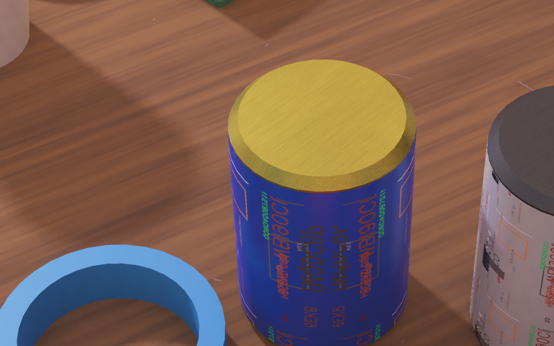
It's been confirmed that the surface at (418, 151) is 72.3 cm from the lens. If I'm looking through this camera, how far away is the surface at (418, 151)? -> 72.3 cm
